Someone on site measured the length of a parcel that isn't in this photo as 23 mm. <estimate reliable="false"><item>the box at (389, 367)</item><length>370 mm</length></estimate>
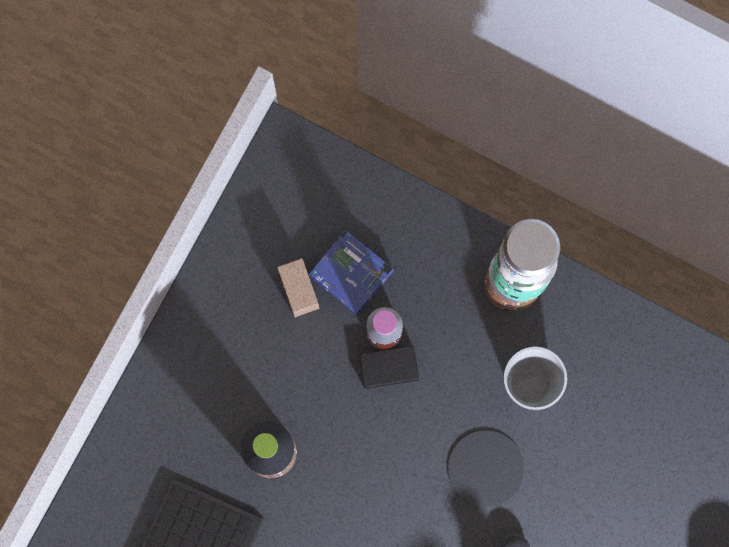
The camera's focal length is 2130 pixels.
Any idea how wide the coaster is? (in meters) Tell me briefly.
Measured across, the coaster comes to 0.1m.

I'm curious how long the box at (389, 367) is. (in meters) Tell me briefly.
The true length of the box at (389, 367), not its pixel size, is 0.07m.

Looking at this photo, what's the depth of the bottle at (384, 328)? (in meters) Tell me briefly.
The camera is separated from the bottle at (384, 328) by 2.68m.

